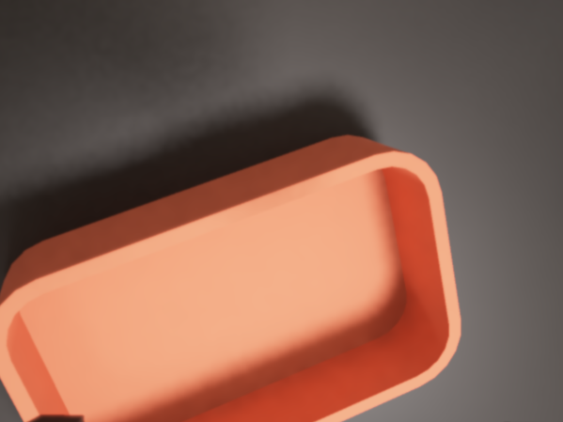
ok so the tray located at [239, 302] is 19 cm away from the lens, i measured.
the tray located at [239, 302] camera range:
19 cm
